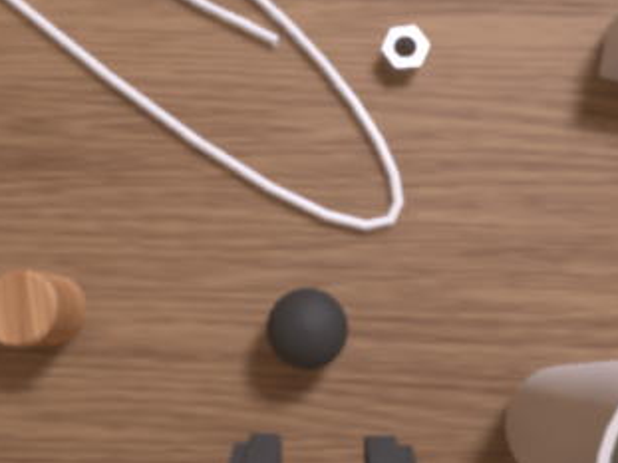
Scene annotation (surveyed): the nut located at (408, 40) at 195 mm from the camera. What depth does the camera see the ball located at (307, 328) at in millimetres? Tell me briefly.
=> Seen from the camera, the ball located at (307, 328) lies at a depth of 157 mm.
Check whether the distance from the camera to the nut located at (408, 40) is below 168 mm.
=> no
